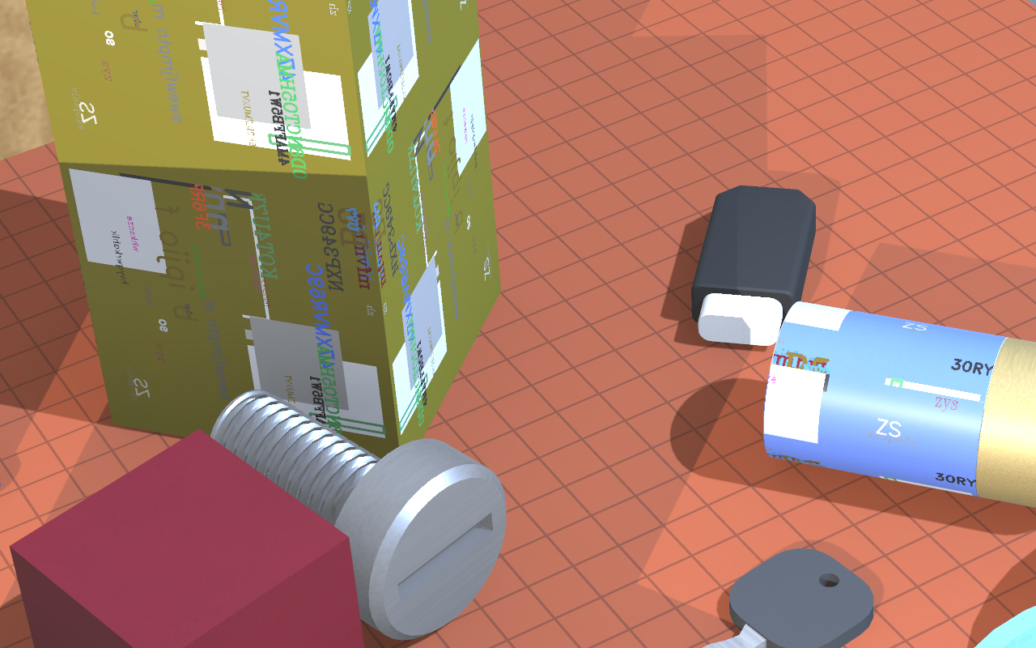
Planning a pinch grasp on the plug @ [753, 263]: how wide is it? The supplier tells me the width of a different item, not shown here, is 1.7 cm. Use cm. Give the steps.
Distance from the camera: about 60.5 cm
Edge pixels: (701, 253), (805, 276)
Size in pixels = sqrt((805 - 701)^2 + (276 - 253)^2) = 107 px
Focal length: about 2710 px
Real size = distance from the camera * size in pixels / focal length = 60.5 * 107 / 2710 = 2.4 cm
